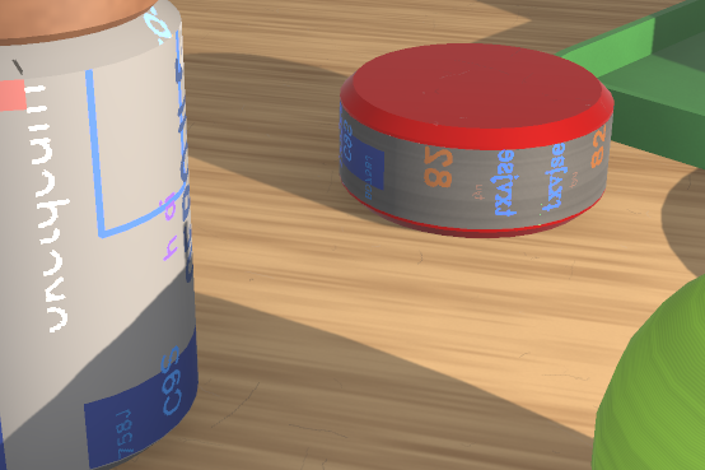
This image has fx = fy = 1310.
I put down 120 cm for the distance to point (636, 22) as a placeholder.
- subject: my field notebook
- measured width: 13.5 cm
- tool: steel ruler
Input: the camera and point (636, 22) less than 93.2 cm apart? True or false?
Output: True
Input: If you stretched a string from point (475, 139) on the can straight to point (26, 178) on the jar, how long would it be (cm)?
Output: 16.1 cm
